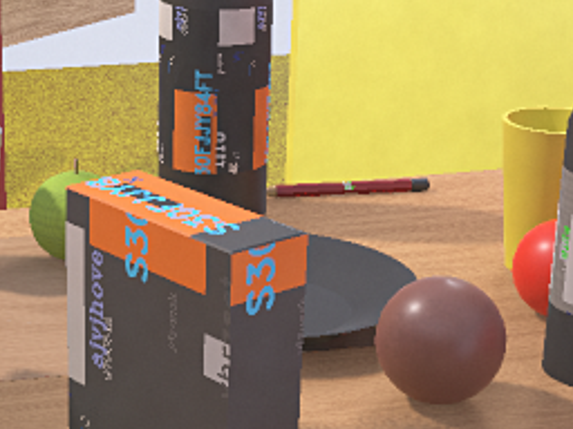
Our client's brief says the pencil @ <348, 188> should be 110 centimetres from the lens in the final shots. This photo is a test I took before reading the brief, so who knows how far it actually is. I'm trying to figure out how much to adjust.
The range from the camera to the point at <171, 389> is 57.5 centimetres.
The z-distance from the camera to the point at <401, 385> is 82.8 centimetres.
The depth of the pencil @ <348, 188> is 118.3 centimetres.
